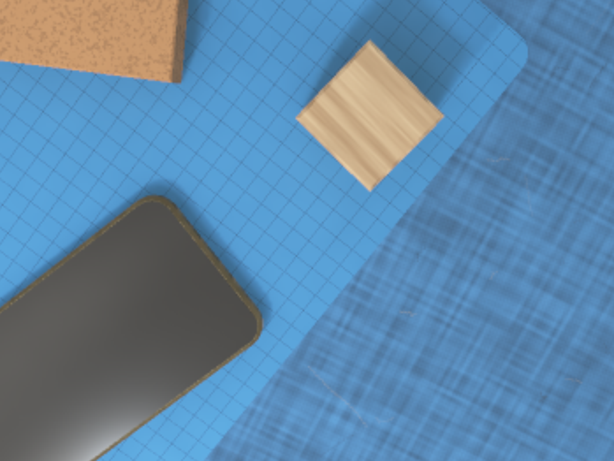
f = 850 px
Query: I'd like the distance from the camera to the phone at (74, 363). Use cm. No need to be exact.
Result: 37 centimetres.
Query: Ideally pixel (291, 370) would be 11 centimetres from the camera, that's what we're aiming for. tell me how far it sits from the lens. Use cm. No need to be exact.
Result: 37 centimetres.
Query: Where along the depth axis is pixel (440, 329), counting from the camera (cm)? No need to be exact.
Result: 37 centimetres.
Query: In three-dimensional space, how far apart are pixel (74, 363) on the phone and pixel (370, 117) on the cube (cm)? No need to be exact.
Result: 17 centimetres.
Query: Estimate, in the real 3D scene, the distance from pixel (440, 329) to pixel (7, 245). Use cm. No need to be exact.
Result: 19 centimetres.
